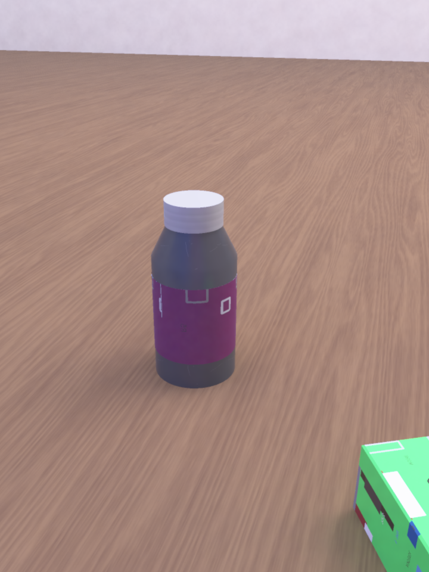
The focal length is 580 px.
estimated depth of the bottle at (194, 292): 284mm.
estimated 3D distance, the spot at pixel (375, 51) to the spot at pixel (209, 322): 2644mm.
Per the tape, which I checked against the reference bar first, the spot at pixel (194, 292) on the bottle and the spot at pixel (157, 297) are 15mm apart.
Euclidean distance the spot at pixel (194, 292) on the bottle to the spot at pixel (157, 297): 15mm.
